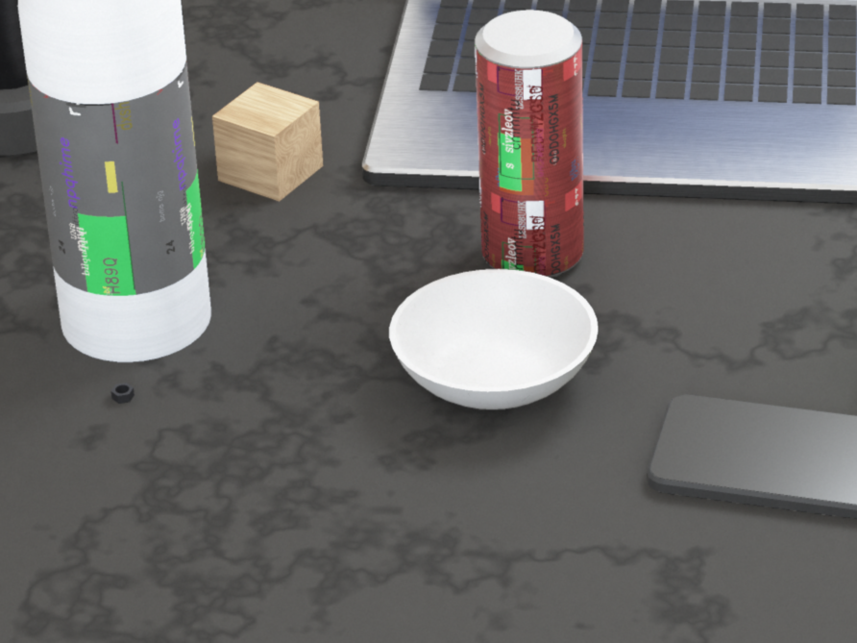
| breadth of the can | 5 cm |
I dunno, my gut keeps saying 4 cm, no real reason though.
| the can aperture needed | 5 cm |
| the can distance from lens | 142 cm |
